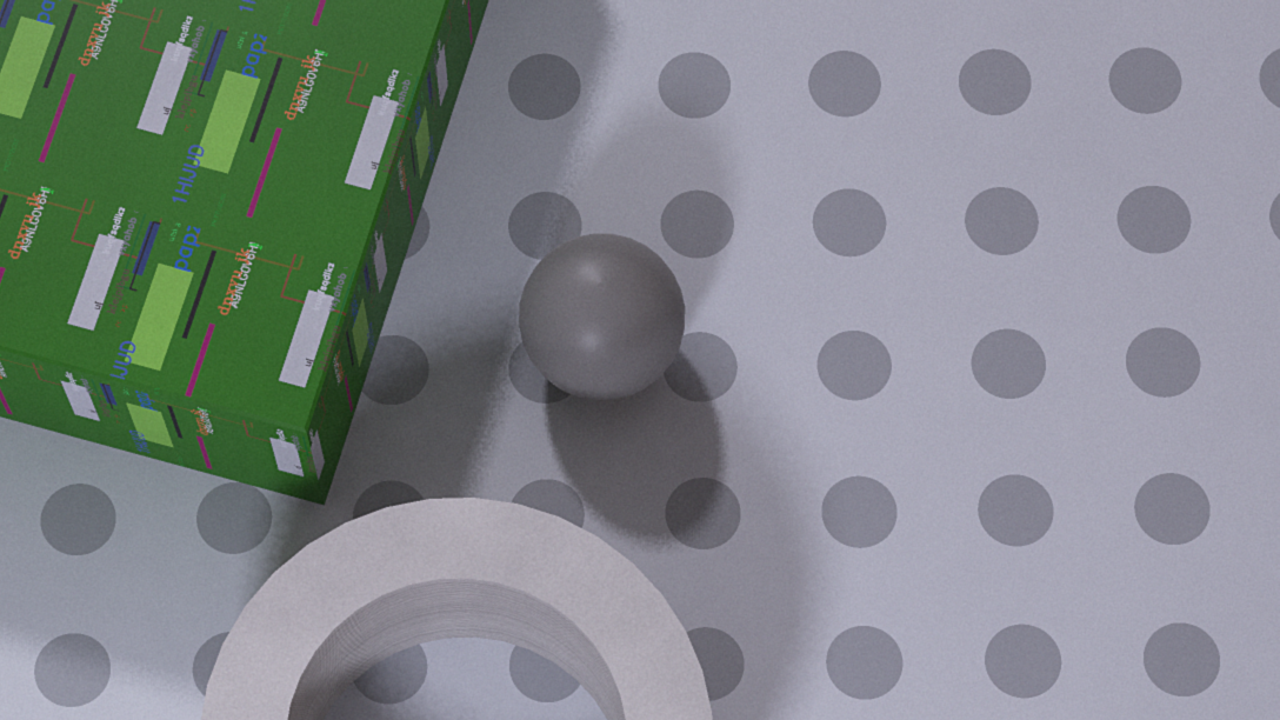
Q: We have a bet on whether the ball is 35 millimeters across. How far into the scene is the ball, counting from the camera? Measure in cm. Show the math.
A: Real size ≈ 3.9 cm
Edge pixels: (519, 316), (684, 316)
Size in pixels = 684 - 519 = 165 px
Focal length ≈ 3500 px
Distance from the camera = focal length · real size / size in pixels = 3500 · 3.9 / 165 = 82.7 cm
